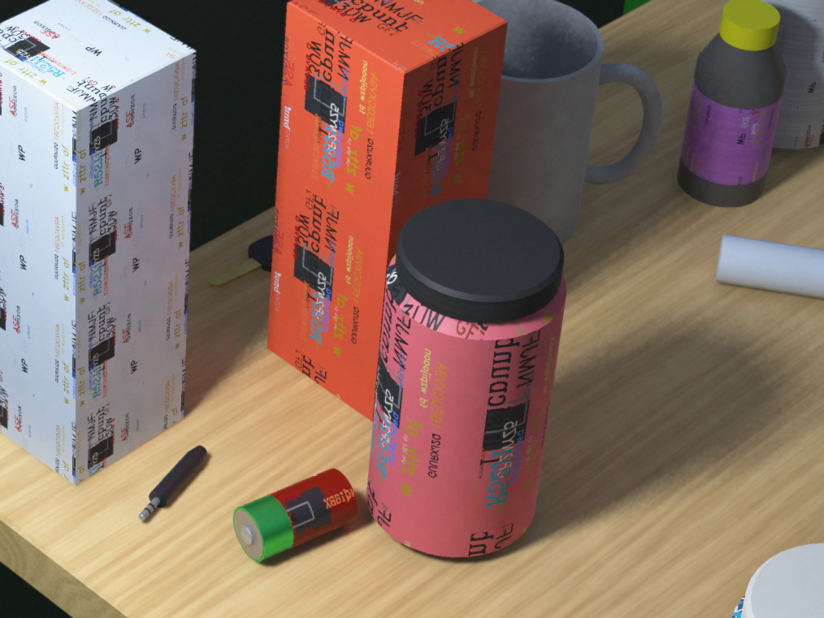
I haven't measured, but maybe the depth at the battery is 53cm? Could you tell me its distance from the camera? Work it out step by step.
True size ≈ 2.6 cm
Edge pixels: (283, 488), (306, 541)
Size in pixels = √((306 - 283)² + (541 - 488)²) = 58 px
Focal length ≈ 2700 px
Depth = focal length × true size / size in pixels = 2700 × 2.6 / 58 = 121.0 cm
